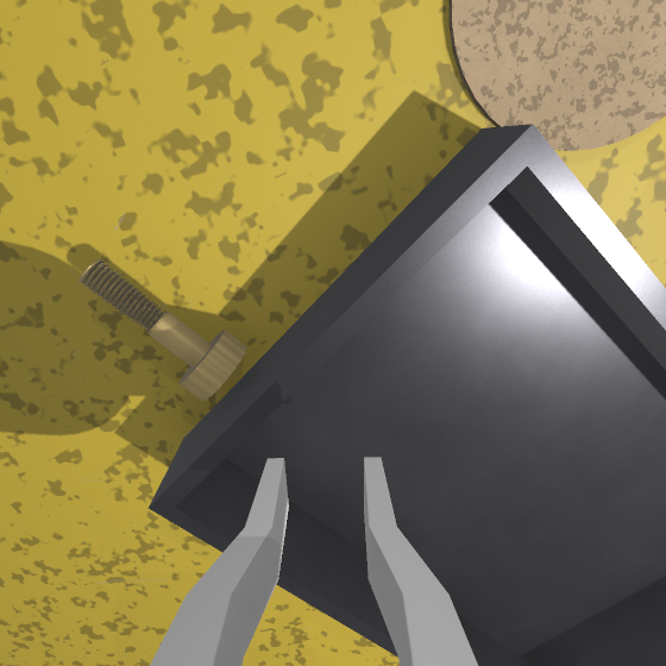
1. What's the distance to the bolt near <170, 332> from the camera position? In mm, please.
169 millimeters
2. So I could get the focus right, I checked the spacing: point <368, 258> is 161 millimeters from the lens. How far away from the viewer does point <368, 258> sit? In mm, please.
161 millimeters
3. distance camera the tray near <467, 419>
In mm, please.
205 millimeters
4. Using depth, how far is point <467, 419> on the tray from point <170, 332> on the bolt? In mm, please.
139 millimeters
